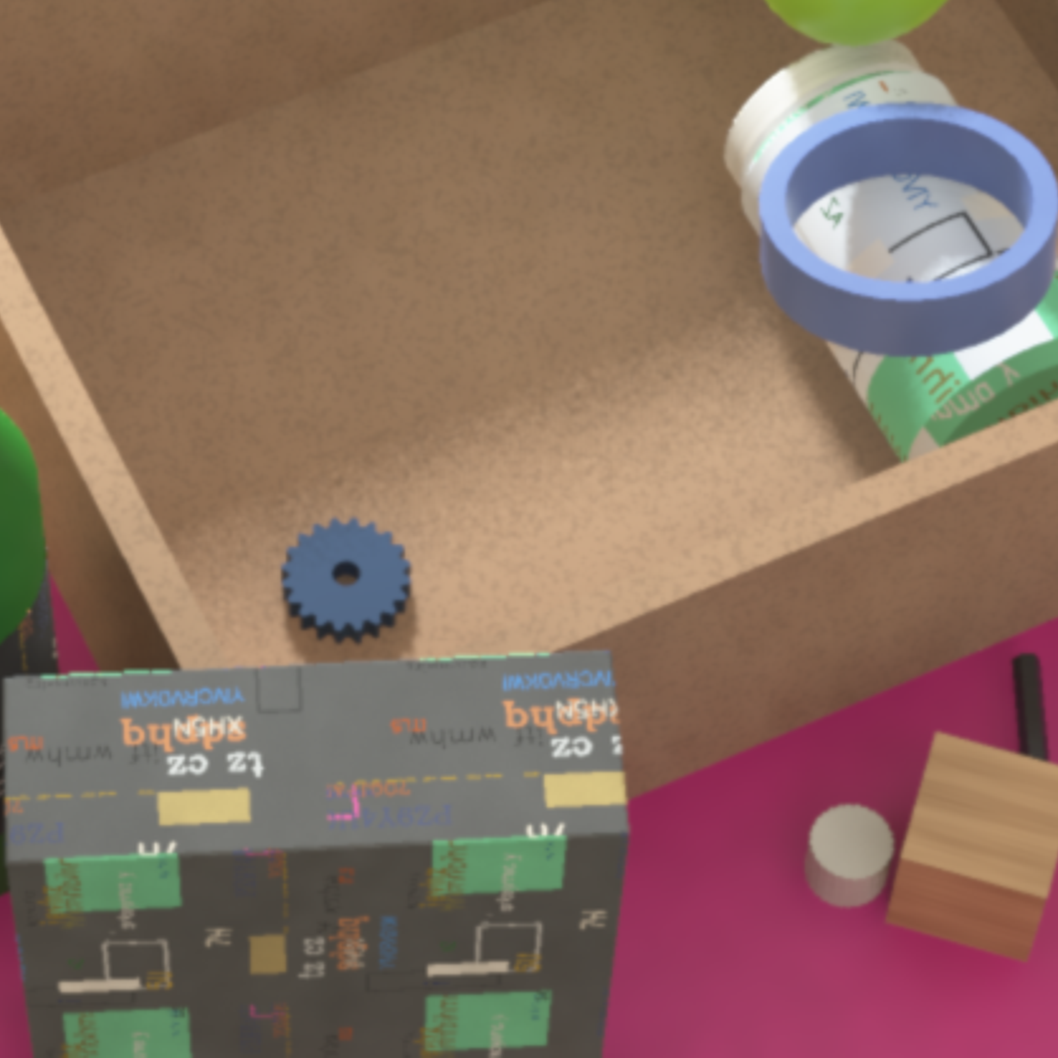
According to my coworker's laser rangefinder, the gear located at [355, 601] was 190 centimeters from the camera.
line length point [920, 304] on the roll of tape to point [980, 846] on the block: 22 centimeters
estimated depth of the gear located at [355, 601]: 190 centimeters
